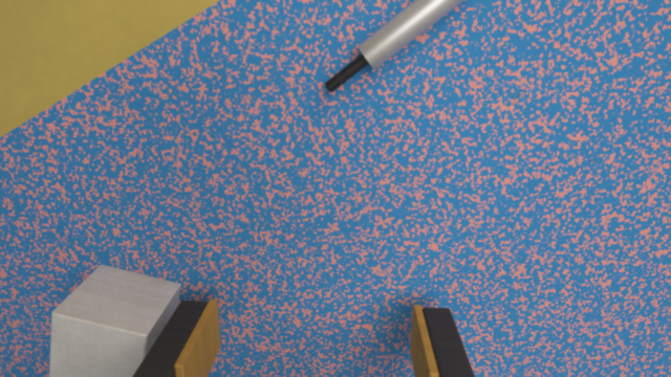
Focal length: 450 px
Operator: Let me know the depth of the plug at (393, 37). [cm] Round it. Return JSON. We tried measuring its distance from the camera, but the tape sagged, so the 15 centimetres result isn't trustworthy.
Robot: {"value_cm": 12}
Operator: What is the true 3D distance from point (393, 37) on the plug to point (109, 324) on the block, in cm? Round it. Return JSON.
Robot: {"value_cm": 12}
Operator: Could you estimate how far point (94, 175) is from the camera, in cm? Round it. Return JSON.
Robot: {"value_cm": 15}
